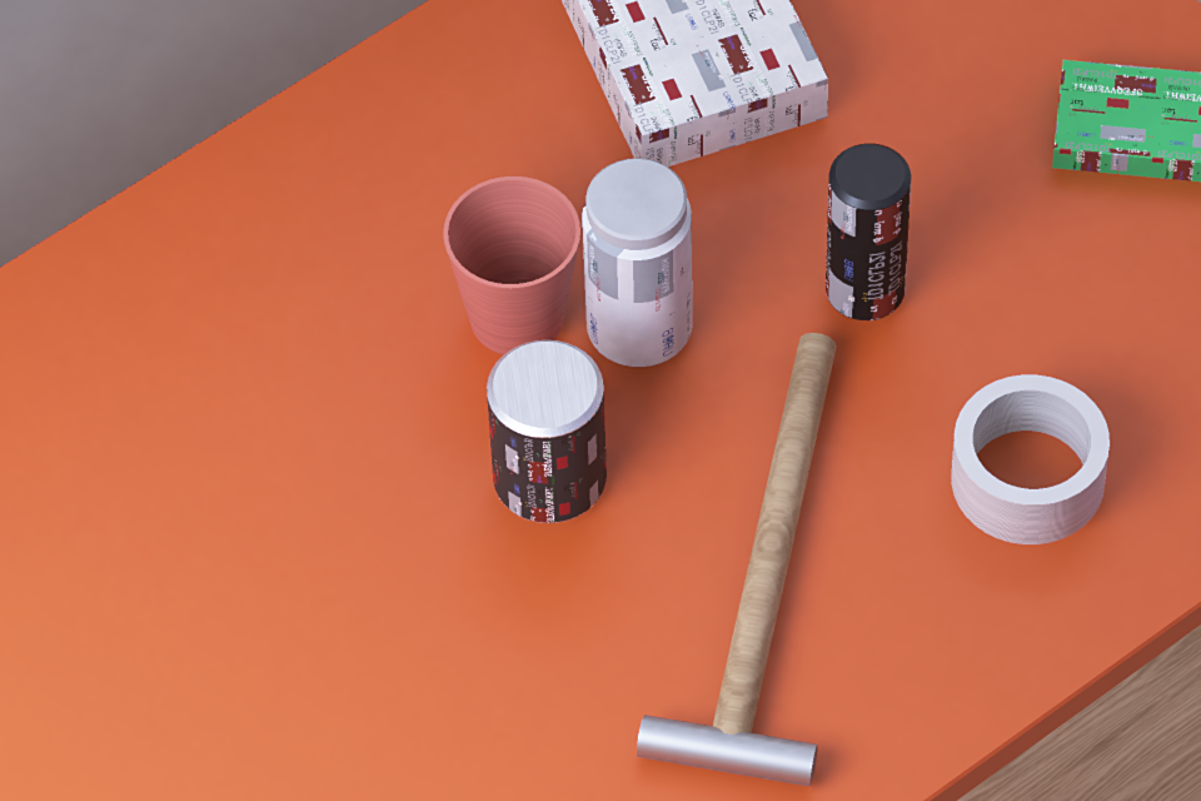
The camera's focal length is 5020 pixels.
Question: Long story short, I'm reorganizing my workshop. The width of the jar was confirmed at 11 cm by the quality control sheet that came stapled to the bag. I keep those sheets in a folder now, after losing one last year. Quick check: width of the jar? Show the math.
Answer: True span = 11.0 cm (your figure)
No estimate is needed, so the answer is 11.0 cm.
